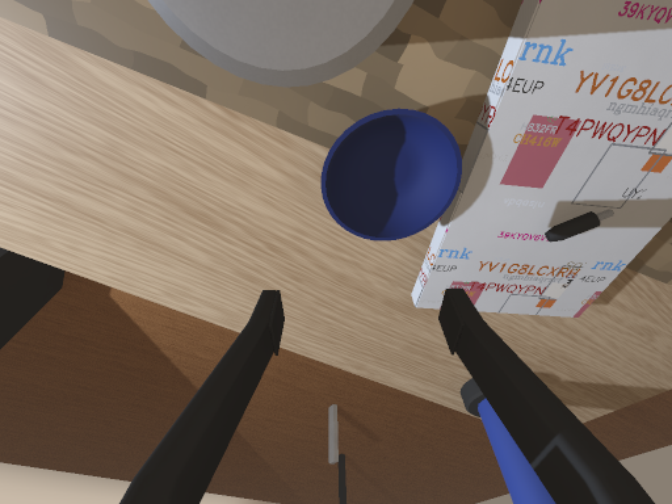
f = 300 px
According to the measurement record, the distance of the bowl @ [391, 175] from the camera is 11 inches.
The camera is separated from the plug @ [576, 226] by 11 inches.
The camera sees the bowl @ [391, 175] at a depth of 11 inches.
